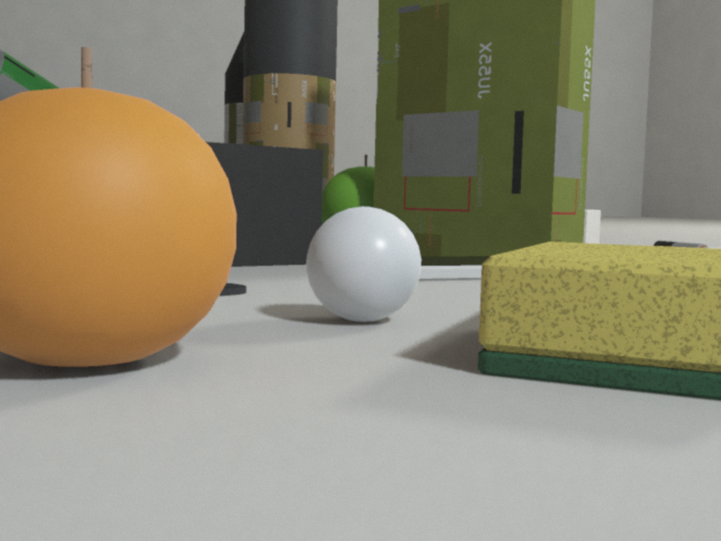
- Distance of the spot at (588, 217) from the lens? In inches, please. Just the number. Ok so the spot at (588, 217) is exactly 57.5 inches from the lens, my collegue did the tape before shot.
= 57.5
